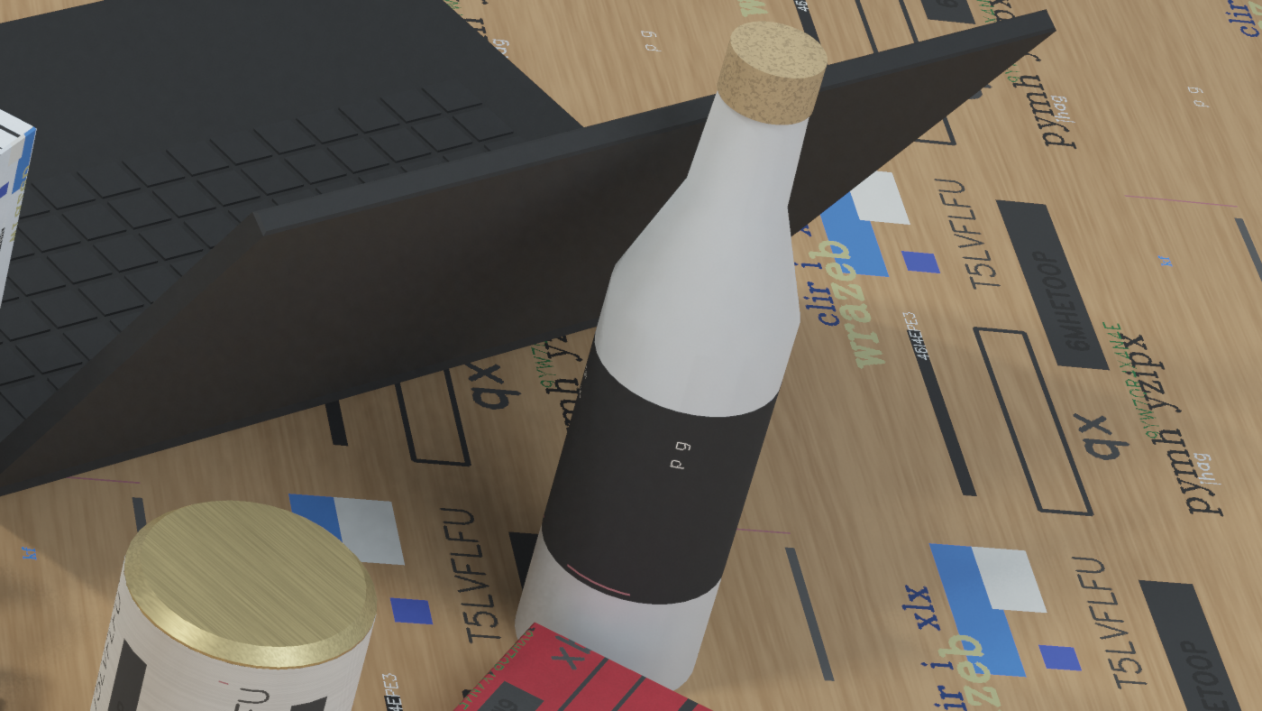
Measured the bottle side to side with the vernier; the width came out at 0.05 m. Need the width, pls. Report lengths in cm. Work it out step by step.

Real span ≈ 5.0 cm (your figure)
So the width is 5.0 cm.
